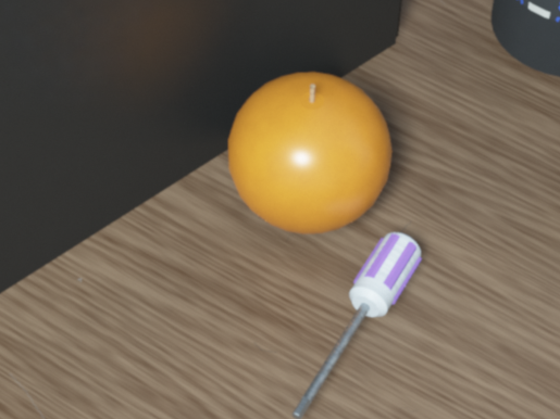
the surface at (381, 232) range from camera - 77.9 cm
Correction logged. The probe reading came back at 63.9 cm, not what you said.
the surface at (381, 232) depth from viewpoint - 63.9 cm
